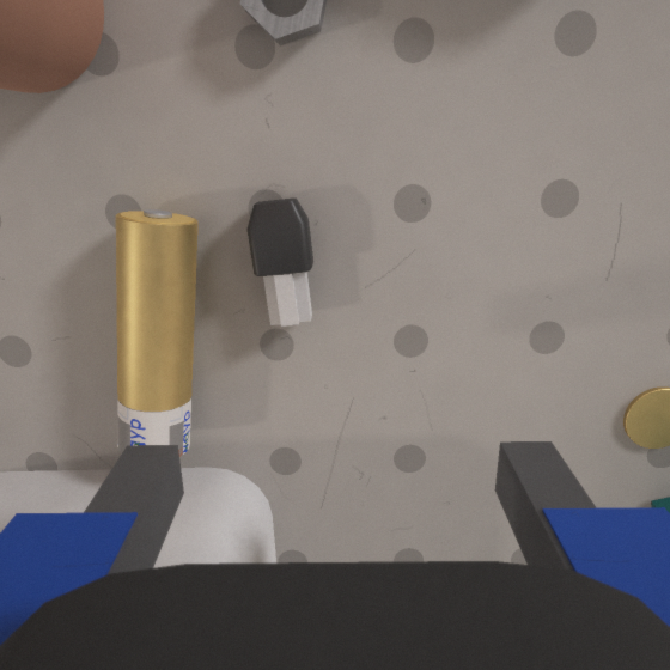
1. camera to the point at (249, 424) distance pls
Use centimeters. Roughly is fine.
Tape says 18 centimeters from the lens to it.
The camera depth at the point at (249, 424) is 18 centimeters.
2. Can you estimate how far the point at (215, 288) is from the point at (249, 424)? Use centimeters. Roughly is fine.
Between the point at (249, 424) and the point at (215, 288), the distance is 5 centimeters.
